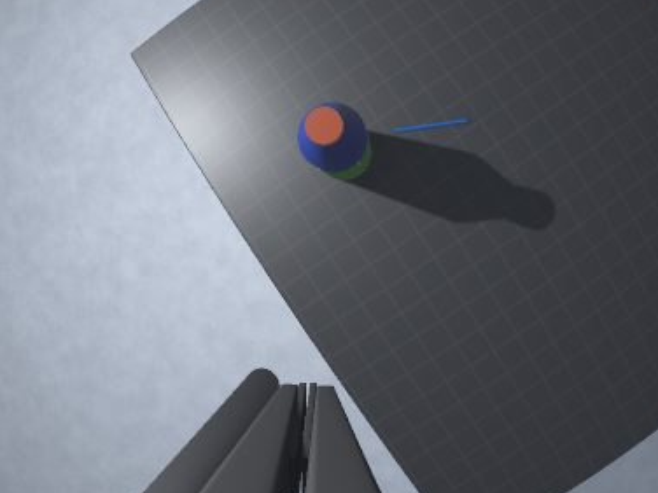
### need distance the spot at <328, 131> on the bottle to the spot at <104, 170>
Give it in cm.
113.4 cm

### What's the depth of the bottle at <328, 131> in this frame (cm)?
40.4 cm

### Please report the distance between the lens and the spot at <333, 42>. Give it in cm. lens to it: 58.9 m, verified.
It looks closer to 58.9 cm, so I'd double-check that 58.9 m.

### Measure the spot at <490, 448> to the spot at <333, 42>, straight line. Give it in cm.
53 cm

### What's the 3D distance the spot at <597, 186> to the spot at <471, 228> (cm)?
16.4 cm

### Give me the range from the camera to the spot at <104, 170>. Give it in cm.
134.6 cm

